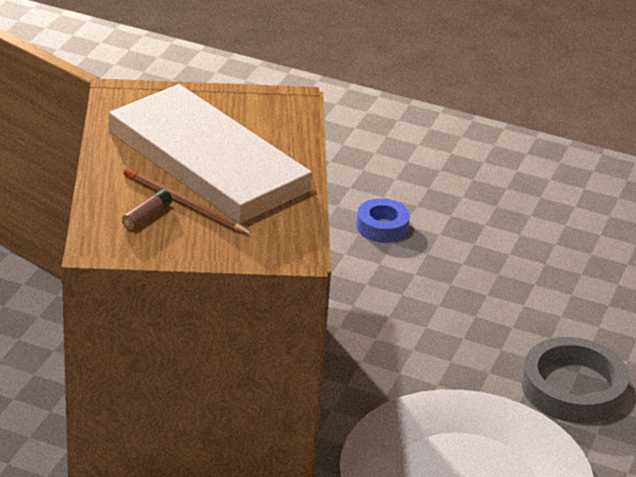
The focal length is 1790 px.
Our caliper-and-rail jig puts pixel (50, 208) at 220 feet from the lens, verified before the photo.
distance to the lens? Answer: It looks closer to 6 feet, so I'd double-check that 220 feet.
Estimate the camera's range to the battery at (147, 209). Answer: I'd estimate 5 feet.
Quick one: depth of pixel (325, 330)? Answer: Its depth is about 5 feet.
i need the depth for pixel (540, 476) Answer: Roughly 5 feet from the viewpoint.
